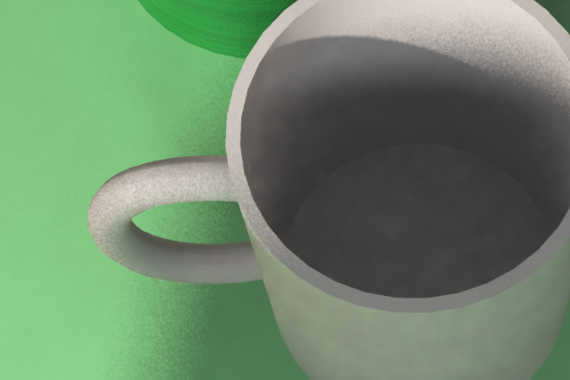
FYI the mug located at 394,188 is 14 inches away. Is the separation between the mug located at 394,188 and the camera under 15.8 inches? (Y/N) Y
